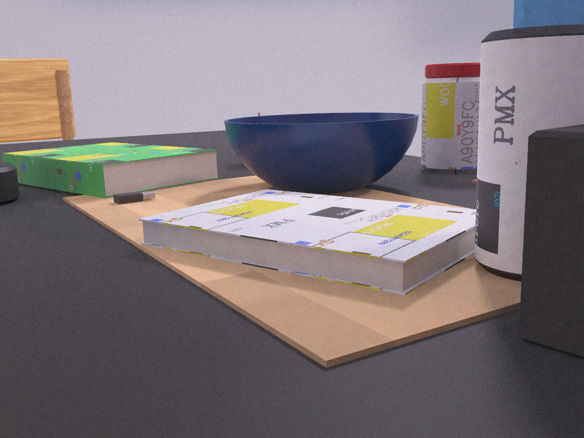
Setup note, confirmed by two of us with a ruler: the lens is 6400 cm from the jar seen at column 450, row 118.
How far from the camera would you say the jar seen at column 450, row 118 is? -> 6400 cm can't be right. It looks like about 67.7 cm.
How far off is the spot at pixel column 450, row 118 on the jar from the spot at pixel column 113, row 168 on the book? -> ~35.6 cm.
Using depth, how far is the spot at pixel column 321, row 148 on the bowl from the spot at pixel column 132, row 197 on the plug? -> ~17.7 cm.
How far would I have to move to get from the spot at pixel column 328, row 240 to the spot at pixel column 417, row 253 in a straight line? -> ~5.3 cm.
